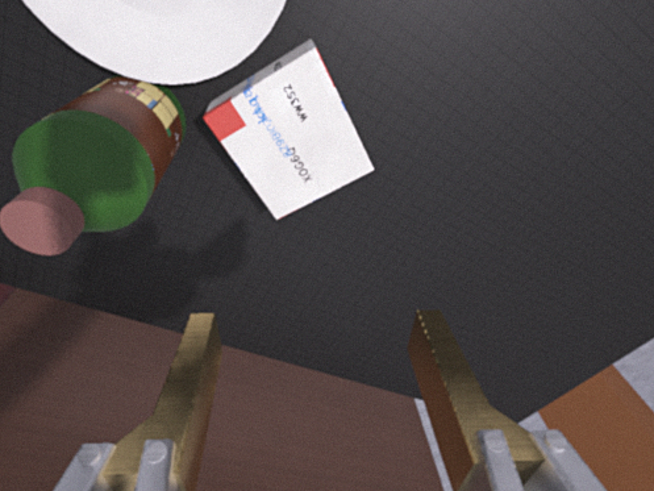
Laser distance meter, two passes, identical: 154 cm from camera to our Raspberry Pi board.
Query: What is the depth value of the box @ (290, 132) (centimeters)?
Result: 26.9 cm
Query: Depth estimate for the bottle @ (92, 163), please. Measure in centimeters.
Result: 18 cm
